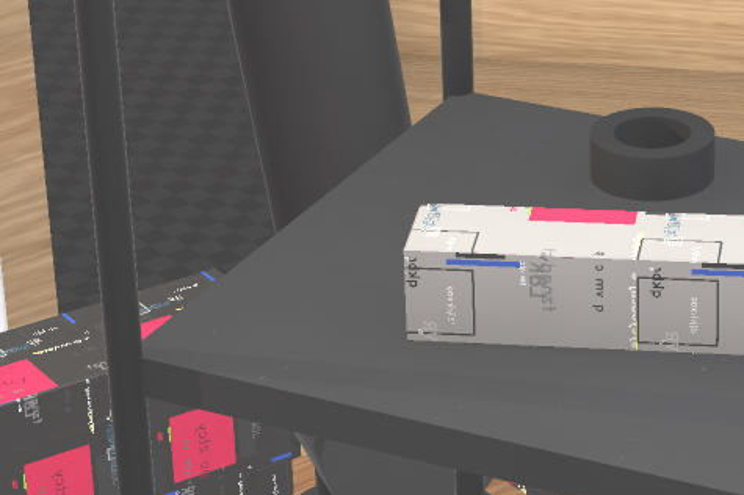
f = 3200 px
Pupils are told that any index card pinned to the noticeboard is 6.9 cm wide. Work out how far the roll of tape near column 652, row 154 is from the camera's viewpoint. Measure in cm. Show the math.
Physical size ≈ 5.0 cm
Edges: (589, 154), (713, 154)
Size in the image = 713 − 589 = 124 px
Distance from the camera = focal length × physical size ÷ size in the image = 3200 × 5.0 ÷ 124 = 129.0 cm
